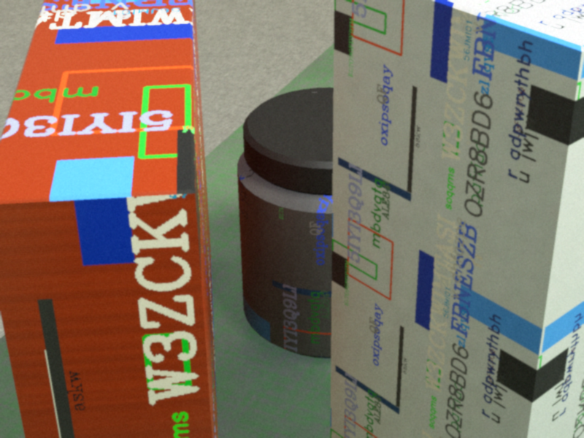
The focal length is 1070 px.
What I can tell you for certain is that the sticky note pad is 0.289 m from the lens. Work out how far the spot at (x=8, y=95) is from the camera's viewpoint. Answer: Depth: 2.144 m.
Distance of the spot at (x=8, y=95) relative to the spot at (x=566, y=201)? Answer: Estimated: 2.03 m.
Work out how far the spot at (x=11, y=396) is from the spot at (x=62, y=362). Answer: Looks like 0.162 m.
